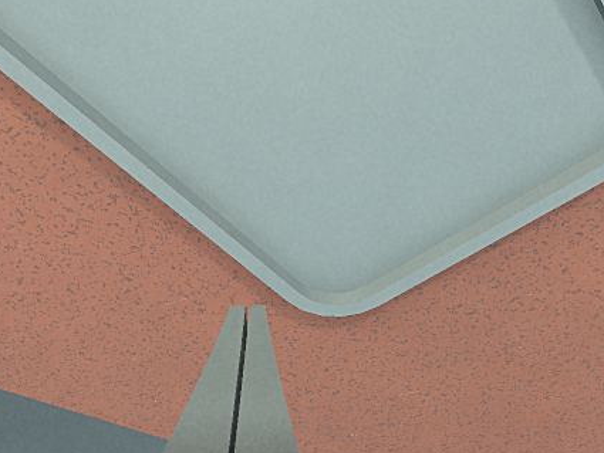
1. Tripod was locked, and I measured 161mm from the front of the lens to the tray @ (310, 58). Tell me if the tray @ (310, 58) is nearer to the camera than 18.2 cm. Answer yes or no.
yes
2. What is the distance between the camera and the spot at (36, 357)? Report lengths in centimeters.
roughly 24.5 cm
